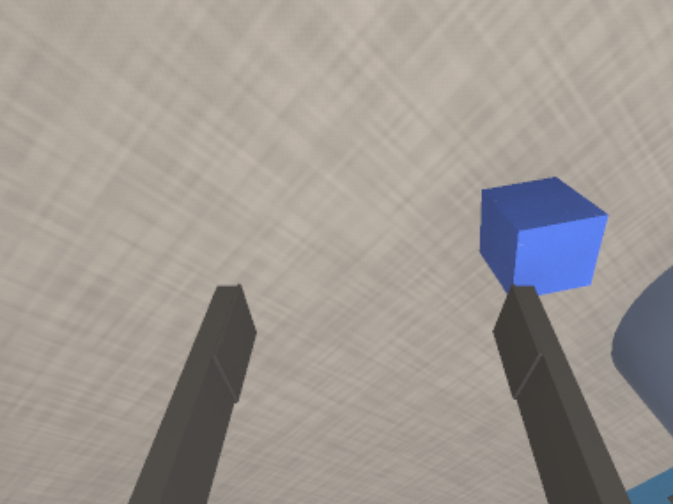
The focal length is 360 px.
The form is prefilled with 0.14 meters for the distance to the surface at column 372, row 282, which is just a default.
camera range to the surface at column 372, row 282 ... 0.144 meters.
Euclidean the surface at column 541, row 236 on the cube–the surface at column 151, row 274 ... 0.129 meters.
